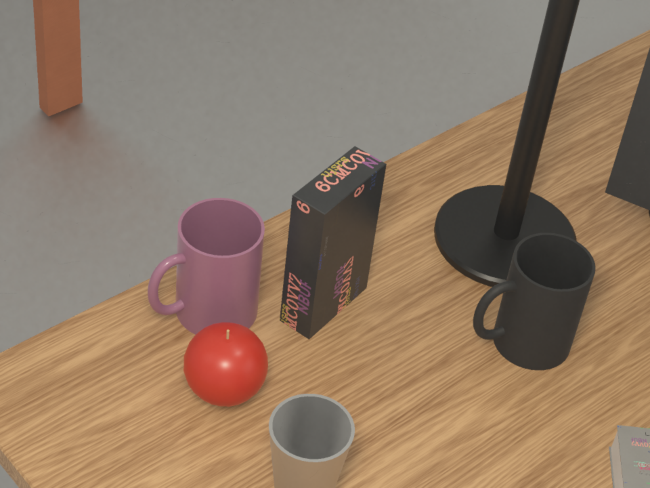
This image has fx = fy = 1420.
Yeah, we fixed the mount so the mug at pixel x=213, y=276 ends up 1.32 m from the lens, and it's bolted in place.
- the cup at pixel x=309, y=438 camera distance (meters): 1.26
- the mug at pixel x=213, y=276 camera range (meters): 1.32
